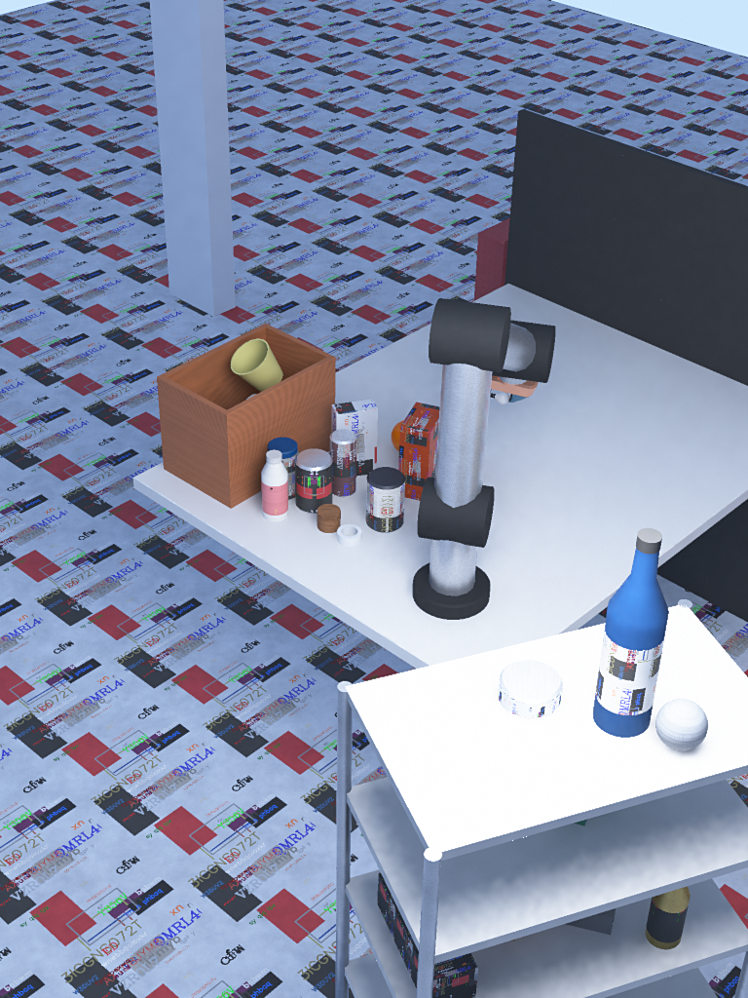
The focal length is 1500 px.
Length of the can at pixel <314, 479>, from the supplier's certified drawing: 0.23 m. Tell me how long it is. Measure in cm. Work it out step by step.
True size = 23.0 cm (your figure)
There's nothing to calculate: the length is 23.0 cm.
